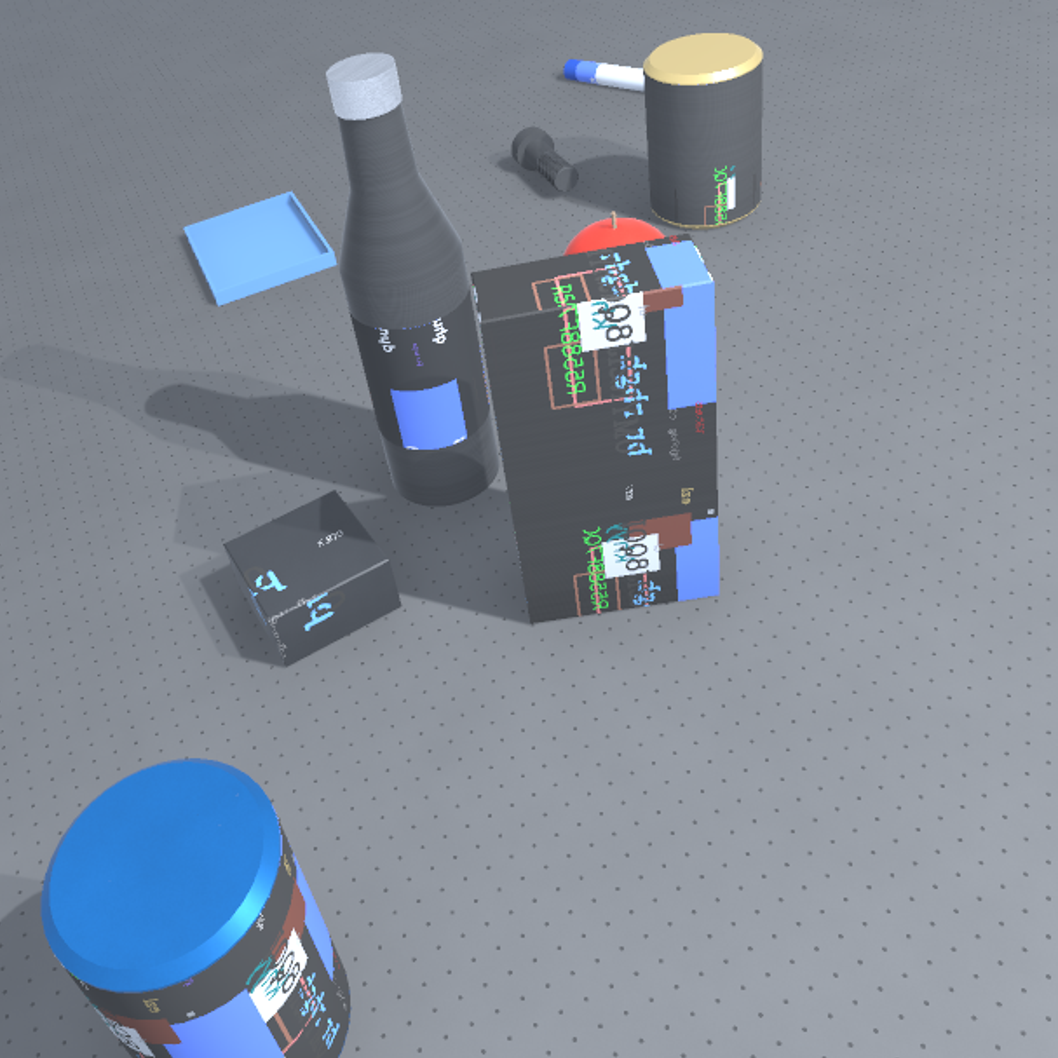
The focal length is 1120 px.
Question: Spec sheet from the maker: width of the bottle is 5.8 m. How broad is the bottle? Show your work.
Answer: 5.8 m can't be right, so I'll go by the picture.
Depth ≈ 52.7 cm
Endpoints: (344, 290), (466, 269)
Apparent size = √((466 - 344)² + (290 - 269)²) = 124 px
Real size = depth · apparent size / focal length = 52.7 · 124 / 1120 = 5.8 cm
